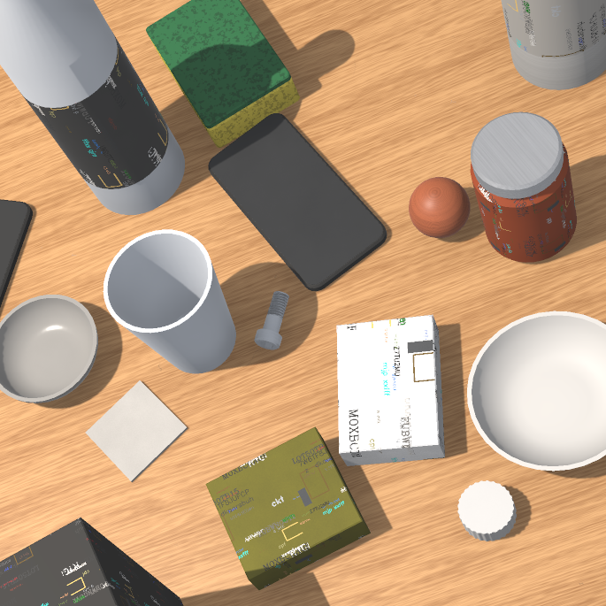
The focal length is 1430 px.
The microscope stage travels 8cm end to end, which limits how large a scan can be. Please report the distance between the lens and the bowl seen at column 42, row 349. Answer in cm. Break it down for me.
Physical size ≈ 8.6 cm
Endpoints: (1, 391), (84, 308)
Size in the image = sqrt((84 - 1)^2 + (391 - 308)^2) = 117 px
Depth = focal length * physical size / size in the image = 1430 * 8.6 / 117 = 105.1 cm
